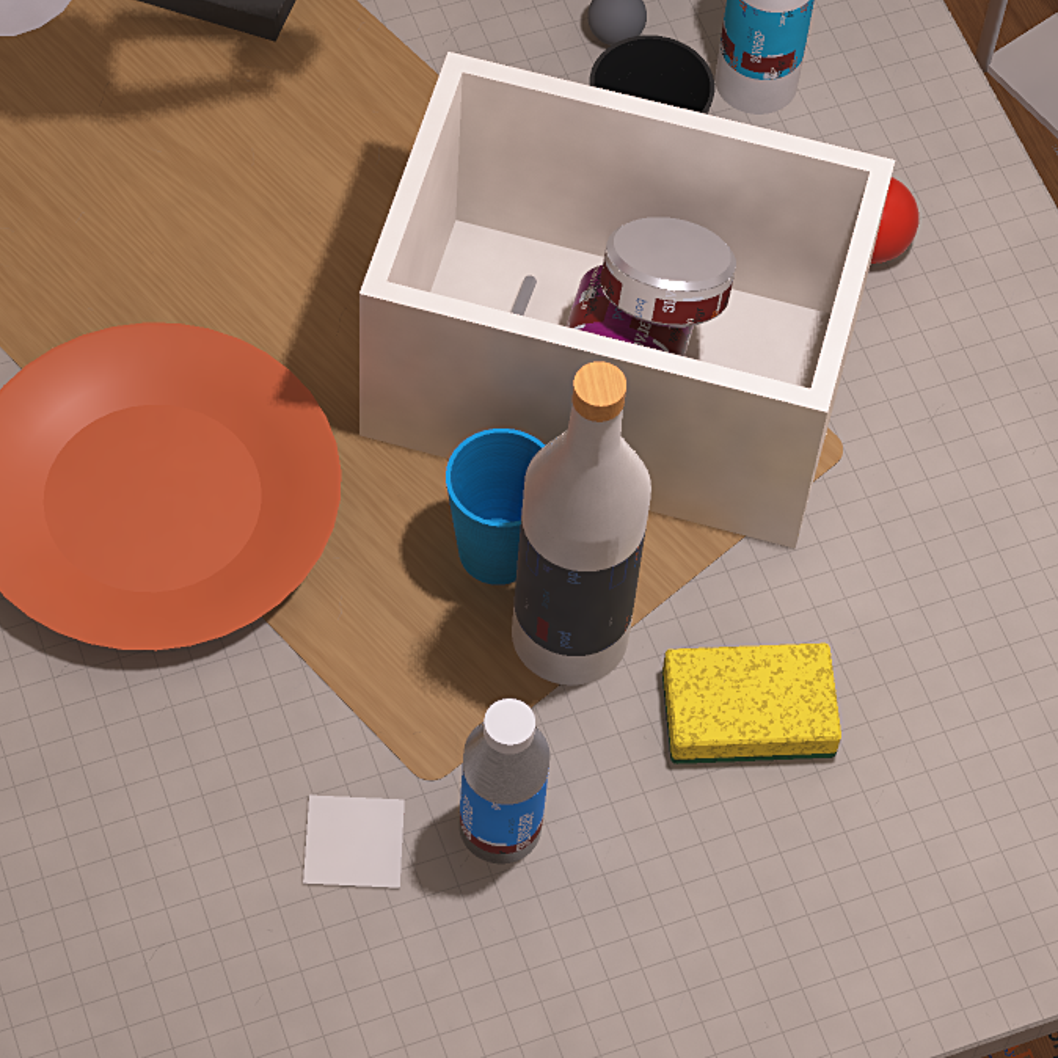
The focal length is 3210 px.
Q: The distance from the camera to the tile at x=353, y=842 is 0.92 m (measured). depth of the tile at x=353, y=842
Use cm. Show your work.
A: Depth = 92.0 cm (given)
Answer: 92.0 cm
